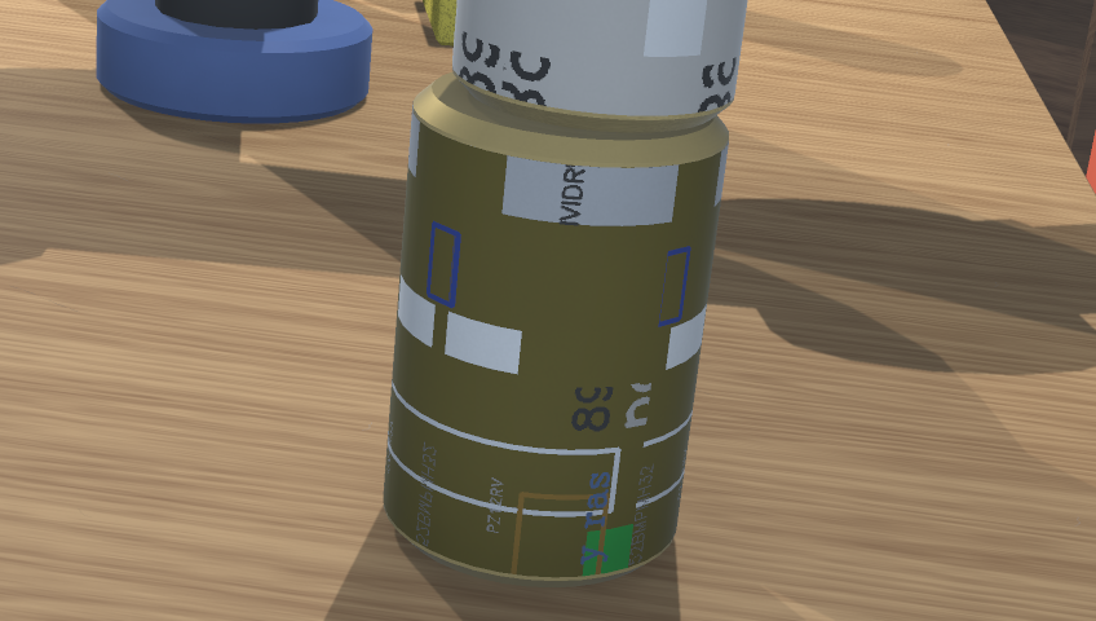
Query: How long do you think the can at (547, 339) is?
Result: around 10.9 cm
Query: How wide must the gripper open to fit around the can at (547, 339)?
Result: around 7.1 cm
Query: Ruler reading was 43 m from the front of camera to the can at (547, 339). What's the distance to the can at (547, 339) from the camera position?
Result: About 42.9 cm, going by the photo. Is 43 m a typo?
